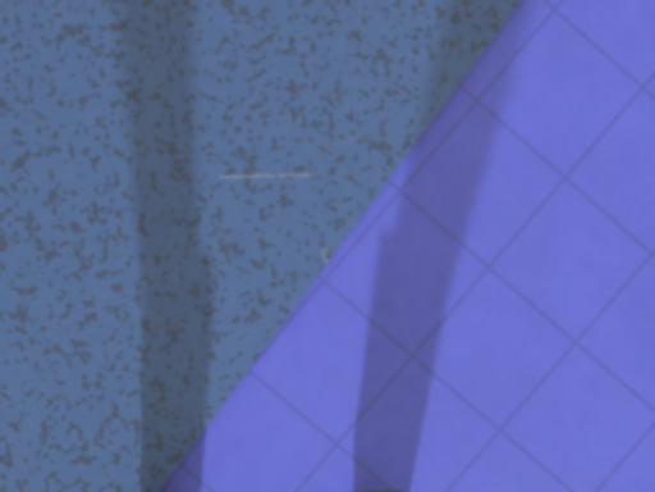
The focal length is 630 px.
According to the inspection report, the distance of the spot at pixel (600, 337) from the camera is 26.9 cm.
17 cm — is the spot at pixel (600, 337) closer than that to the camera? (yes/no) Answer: No
